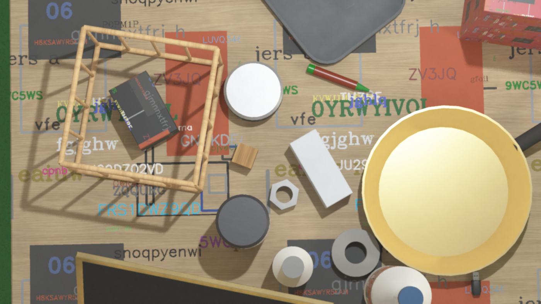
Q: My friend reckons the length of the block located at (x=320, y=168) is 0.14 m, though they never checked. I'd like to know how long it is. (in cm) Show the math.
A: Distance from the camera: about 194.1 cm
Edges: (301, 136), (339, 200)
Size in the image = sqrt((339 - 301)^2 + (200 - 136)^2) = 74 px
Focal length: about 1380 px
Actual size = distance from the camera * size in the image / focal length = 194.1 * 74 / 1380 = 10.4 cm
